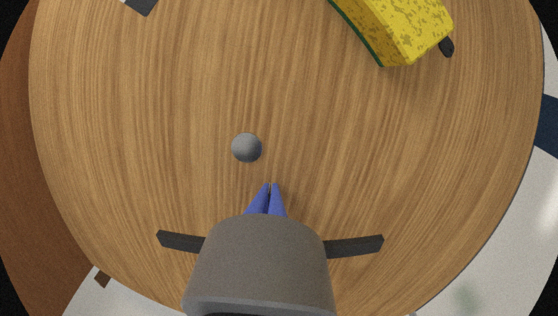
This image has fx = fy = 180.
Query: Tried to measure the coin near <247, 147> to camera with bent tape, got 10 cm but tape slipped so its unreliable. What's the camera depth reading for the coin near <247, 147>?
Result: Roughly 13.5 cm.
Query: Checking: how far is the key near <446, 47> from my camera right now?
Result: Roughly 9 cm.
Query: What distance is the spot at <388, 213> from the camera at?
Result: Roughly 16 cm.
